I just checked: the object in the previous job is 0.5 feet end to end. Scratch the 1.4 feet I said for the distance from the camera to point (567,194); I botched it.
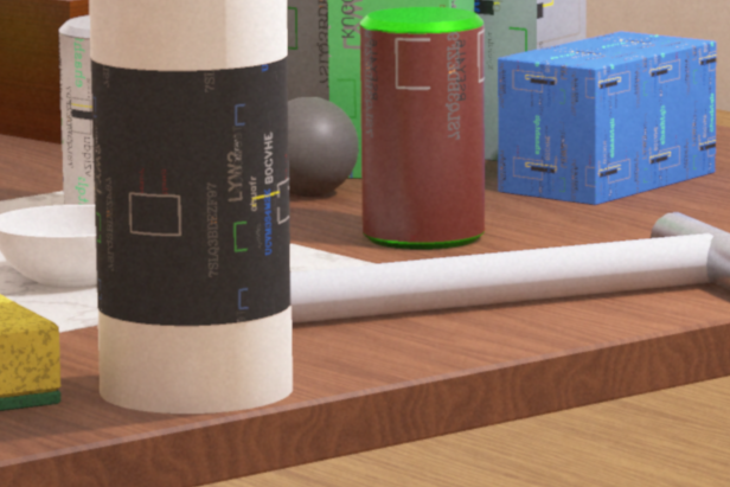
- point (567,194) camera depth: 7.4 feet.
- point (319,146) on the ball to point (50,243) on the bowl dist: 0.9 feet.
